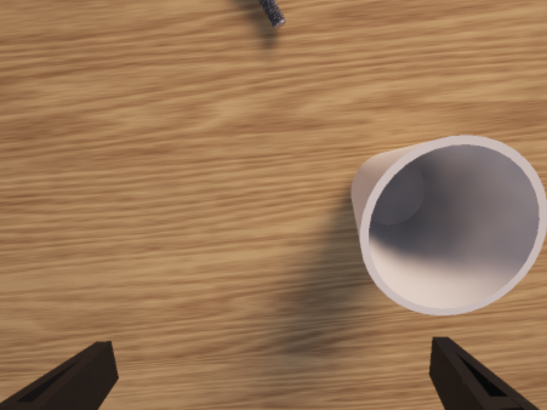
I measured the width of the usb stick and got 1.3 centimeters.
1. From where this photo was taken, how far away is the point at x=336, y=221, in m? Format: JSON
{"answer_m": 0.212}
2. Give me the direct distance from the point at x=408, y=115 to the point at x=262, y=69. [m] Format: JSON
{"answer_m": 0.087}
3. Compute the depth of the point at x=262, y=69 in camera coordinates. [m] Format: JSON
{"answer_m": 0.198}
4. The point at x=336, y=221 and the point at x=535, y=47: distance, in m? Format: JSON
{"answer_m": 0.146}
